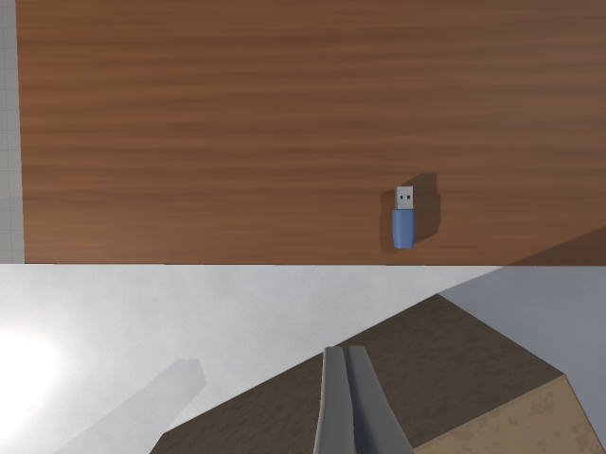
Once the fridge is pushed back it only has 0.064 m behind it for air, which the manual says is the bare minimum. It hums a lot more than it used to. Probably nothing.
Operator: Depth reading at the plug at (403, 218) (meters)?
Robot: about 0.179 m
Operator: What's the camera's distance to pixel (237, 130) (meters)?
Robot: about 0.19 m
